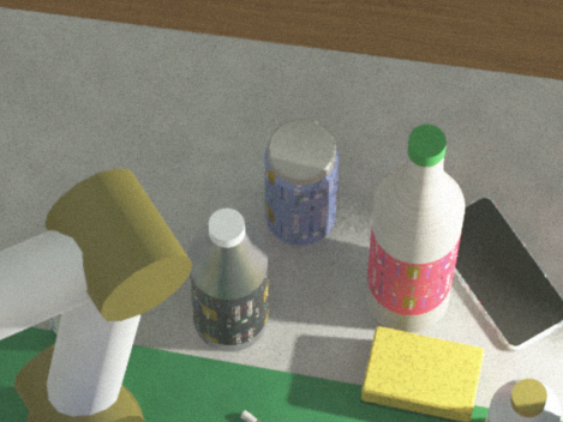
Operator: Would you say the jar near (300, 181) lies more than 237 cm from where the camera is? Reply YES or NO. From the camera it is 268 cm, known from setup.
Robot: YES
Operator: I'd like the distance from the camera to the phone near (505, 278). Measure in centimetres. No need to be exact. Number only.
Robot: 281
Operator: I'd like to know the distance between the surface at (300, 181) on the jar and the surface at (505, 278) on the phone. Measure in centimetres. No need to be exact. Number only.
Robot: 31
